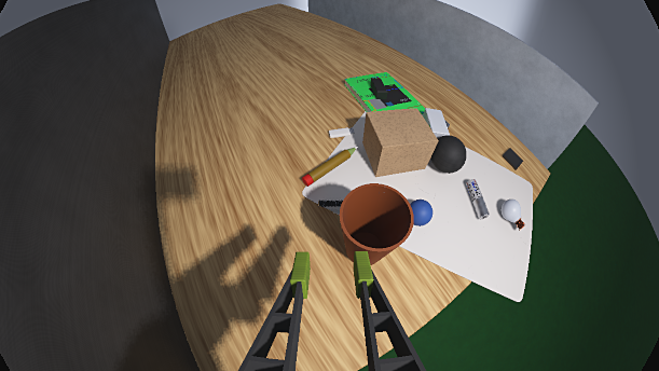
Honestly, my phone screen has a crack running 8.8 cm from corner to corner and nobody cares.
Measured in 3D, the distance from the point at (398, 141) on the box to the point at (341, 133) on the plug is 14 cm.
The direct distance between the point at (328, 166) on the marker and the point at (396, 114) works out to 14 cm.
